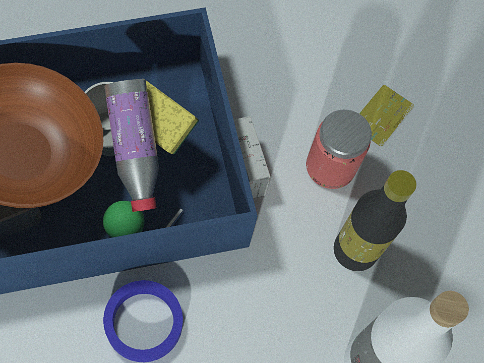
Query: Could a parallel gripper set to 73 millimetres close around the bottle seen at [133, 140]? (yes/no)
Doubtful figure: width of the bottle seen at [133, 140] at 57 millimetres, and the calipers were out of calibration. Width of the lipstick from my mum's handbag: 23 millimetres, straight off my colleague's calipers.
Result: Yes.
